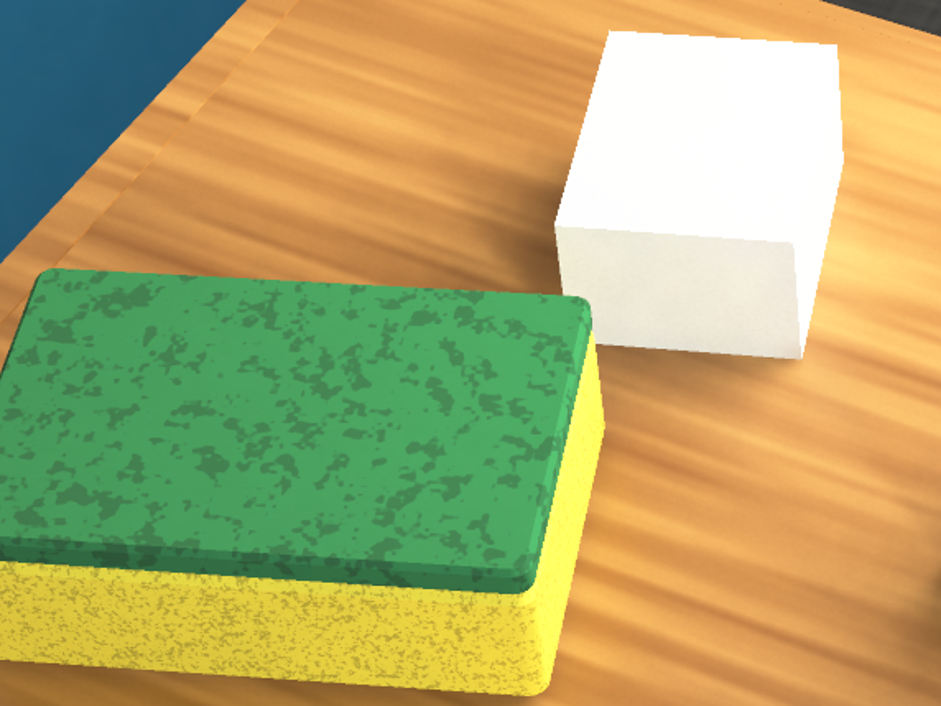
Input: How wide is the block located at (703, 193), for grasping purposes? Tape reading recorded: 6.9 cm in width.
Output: 6.9 cm
